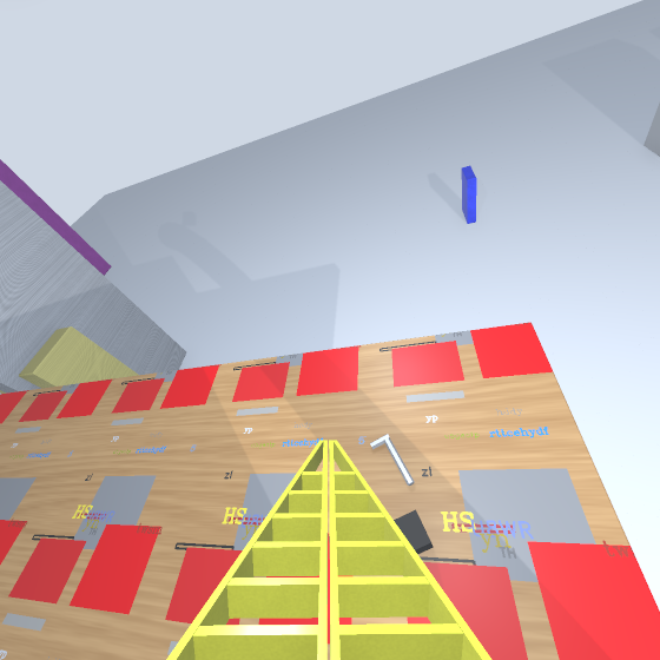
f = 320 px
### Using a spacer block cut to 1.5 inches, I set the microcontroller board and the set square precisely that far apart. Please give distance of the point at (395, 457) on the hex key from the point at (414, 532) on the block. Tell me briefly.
Roughly 3.5 inches.

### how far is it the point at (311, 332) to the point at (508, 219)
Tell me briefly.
Just about 46.7 inches.

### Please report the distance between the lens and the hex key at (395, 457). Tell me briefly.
I'd estimate 15.9 inches.

